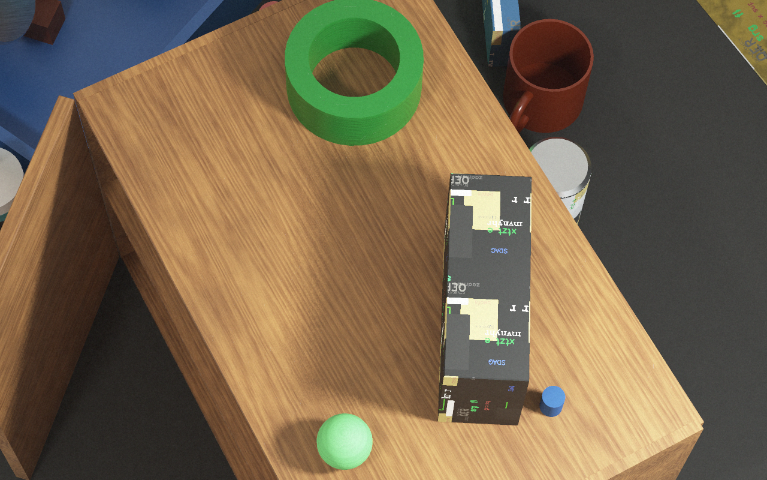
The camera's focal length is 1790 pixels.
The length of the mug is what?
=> 0.12 metres
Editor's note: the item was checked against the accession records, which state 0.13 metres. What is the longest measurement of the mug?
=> 0.13 metres
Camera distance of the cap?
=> 1.53 metres
